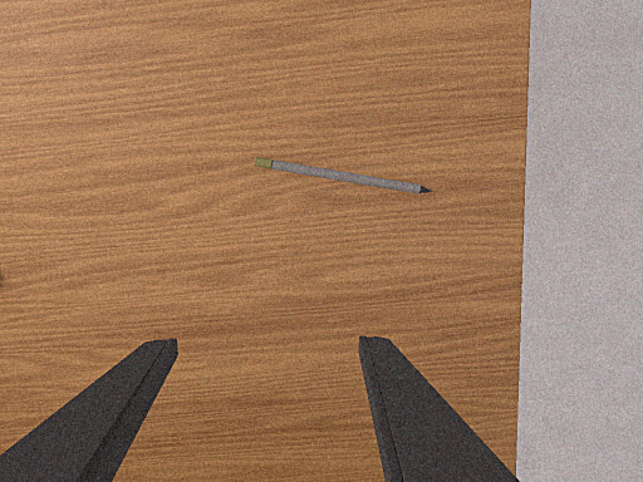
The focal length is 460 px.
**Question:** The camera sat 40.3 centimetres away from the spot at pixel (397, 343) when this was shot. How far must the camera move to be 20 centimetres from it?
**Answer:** 20.3 centimetres

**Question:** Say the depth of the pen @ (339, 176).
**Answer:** 35.2 centimetres

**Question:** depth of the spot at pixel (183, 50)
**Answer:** 33.2 centimetres

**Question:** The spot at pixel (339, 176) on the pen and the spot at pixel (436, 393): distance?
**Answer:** 28.6 centimetres

